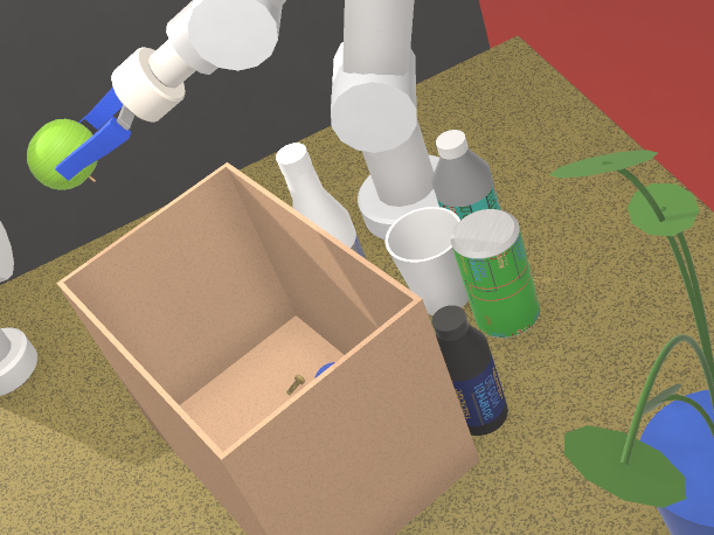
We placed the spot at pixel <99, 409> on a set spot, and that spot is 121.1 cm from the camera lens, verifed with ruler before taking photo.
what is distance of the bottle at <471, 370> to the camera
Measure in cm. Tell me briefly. Seen from the camera, the bottle at <471, 370> lies at a depth of 98.3 cm.
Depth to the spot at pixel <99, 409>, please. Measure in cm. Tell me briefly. The spot at pixel <99, 409> sits 121.1 cm from the camera.
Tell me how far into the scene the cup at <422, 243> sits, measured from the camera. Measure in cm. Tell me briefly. The cup at <422, 243> has a depth from the camera of 117.2 cm.
